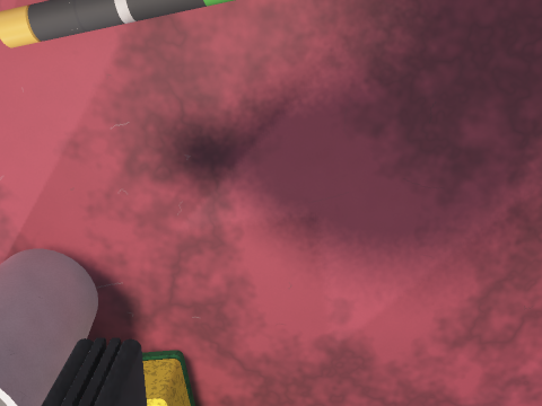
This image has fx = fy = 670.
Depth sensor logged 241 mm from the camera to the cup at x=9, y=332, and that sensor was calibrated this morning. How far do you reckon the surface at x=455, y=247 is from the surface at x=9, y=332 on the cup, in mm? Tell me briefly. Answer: 183 mm
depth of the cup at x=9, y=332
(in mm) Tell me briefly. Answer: Depth: 241 mm.
